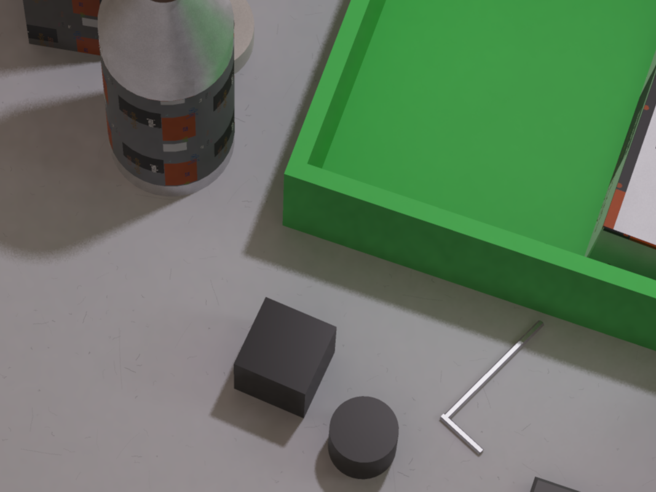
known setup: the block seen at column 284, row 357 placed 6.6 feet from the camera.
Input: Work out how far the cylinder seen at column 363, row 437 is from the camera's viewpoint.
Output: Approximately 6.6 feet.
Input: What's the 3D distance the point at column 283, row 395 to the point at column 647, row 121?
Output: Approximately 0.9 feet.
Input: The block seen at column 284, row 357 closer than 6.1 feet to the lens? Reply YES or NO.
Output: NO.
